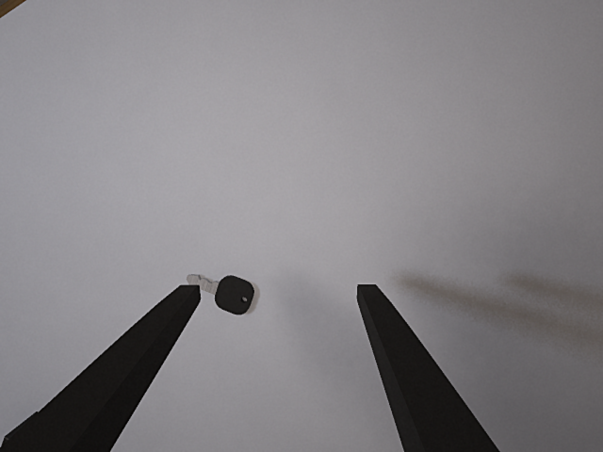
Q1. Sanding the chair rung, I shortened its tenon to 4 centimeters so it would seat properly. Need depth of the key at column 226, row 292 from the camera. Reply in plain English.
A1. The depth is 19 centimeters.

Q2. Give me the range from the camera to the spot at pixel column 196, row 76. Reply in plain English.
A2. Around 17 centimeters.

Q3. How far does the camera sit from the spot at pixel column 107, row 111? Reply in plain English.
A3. Close to 18 centimeters.

